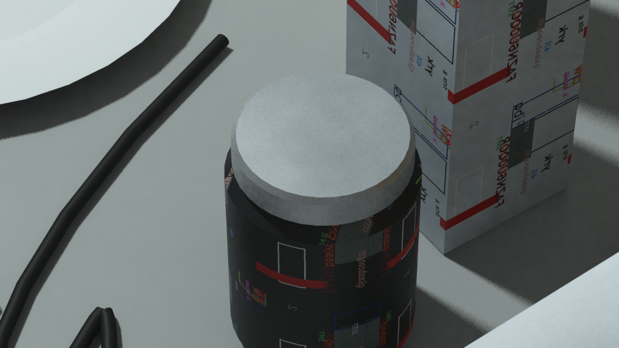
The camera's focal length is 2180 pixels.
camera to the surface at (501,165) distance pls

~0.884 meters.

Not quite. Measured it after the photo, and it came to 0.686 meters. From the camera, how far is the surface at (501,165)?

0.686 meters.

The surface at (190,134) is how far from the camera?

~0.736 meters.

